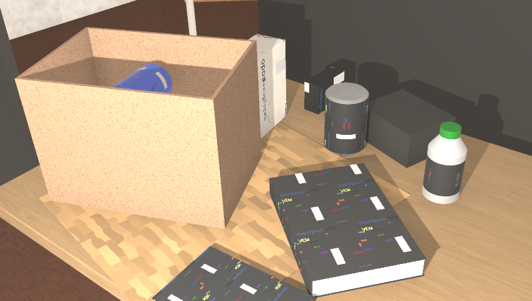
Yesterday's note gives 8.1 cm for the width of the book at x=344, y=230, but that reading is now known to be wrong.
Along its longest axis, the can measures 12.5 cm.
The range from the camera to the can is 100 cm.
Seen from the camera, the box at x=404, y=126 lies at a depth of 100.1 cm.
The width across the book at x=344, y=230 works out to 16.3 cm.
